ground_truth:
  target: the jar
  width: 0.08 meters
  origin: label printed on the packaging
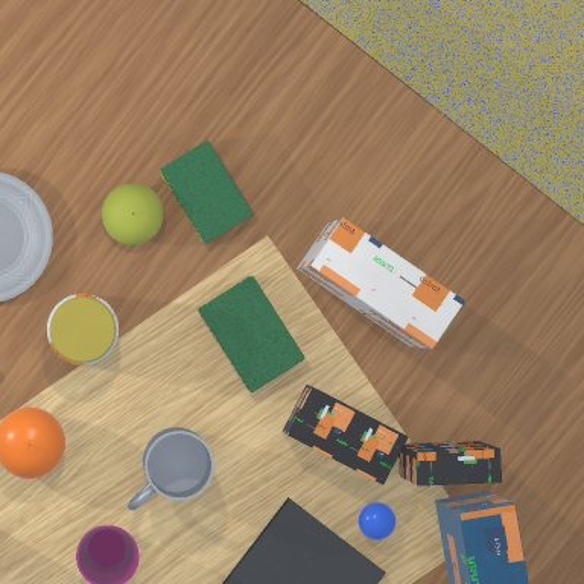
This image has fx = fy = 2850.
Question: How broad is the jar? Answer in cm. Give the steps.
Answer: Actual size = 8.0 cm (given)
No estimate is needed, so the answer is 8.0 cm.
